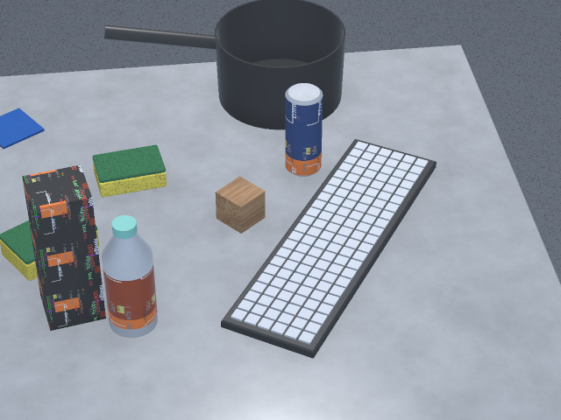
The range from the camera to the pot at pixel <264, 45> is 7 ft.
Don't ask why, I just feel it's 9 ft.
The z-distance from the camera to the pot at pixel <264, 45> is 7 ft.
